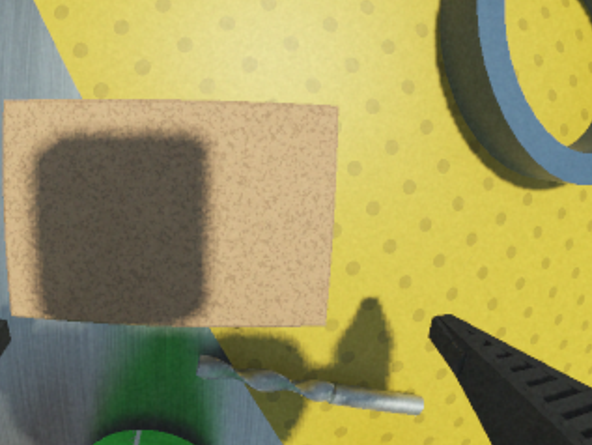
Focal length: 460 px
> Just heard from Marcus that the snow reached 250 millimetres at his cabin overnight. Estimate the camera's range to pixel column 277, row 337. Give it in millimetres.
152 mm
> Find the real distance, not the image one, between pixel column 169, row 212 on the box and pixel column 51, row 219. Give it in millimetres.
25 mm
